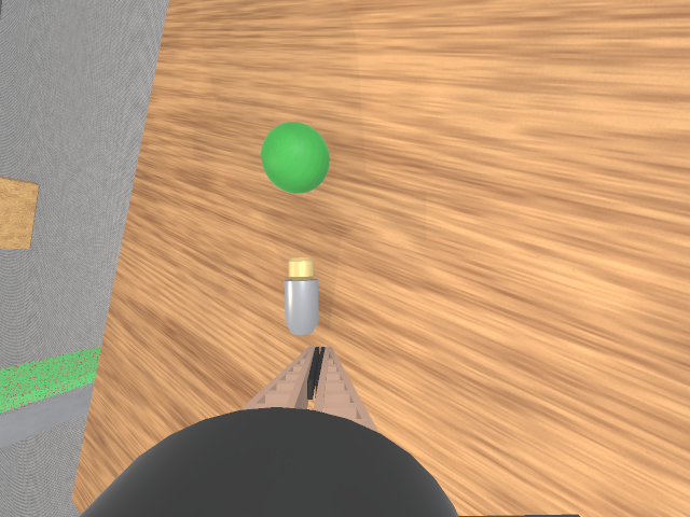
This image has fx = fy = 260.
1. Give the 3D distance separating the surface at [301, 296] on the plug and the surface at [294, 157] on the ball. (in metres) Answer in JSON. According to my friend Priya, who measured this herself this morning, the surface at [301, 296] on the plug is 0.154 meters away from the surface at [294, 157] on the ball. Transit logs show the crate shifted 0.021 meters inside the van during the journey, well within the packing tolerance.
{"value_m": 0.154}
